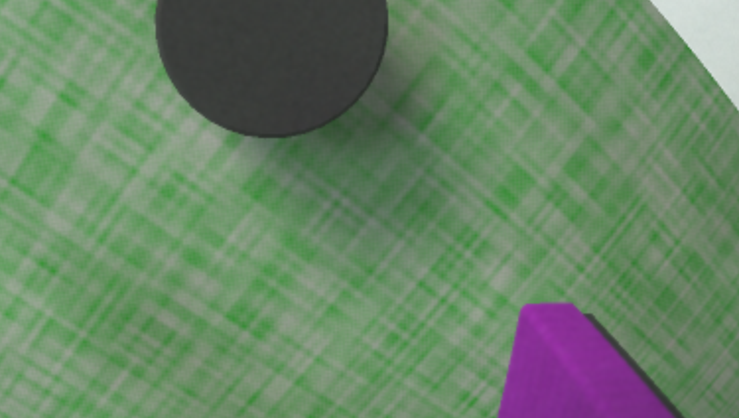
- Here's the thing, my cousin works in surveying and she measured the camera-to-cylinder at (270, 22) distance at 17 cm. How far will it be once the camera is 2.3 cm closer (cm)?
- That comes to 14.7 cm.
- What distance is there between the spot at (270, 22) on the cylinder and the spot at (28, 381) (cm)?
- Straight line: 15.1 cm.
